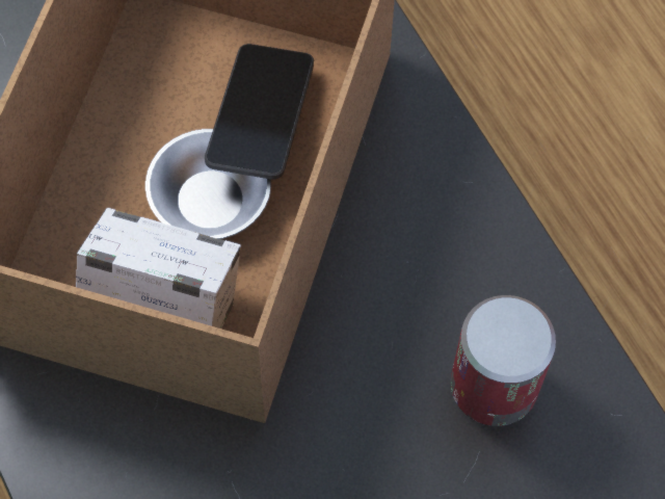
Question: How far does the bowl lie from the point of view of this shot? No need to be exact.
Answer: Maybe 136 cm.

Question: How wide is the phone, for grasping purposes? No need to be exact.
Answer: Close to 7 cm.

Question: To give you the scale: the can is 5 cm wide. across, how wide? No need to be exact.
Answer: That's given as 5 cm.

